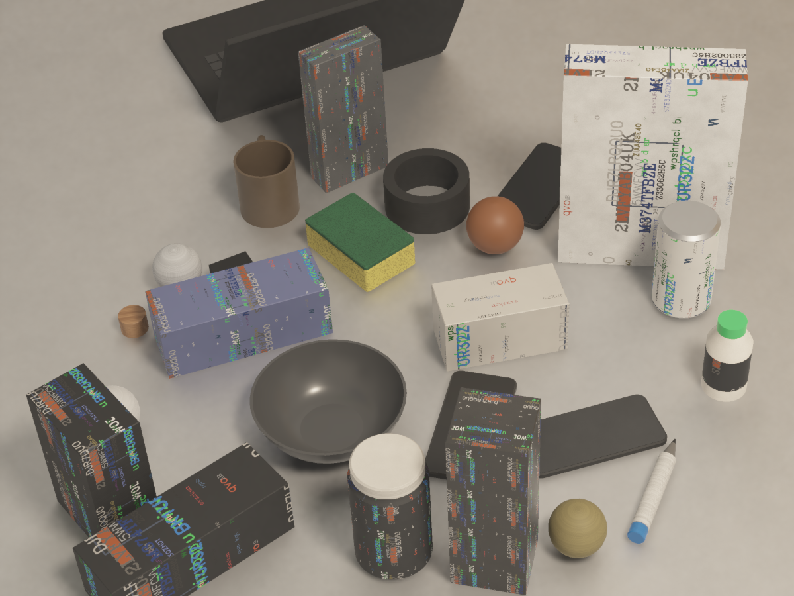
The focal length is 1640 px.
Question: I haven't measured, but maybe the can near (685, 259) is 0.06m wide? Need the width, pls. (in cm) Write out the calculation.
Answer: Distance ≈ 176.4 cm
Opposite edges: (655, 256), (715, 262)
Size in the image = √((715 − 655)² + (262 − 256)²) = 60 px
Actual size = distance × size in the image ÷ focal length = 176.4 × 60 ÷ 1640 = 6.5 cm
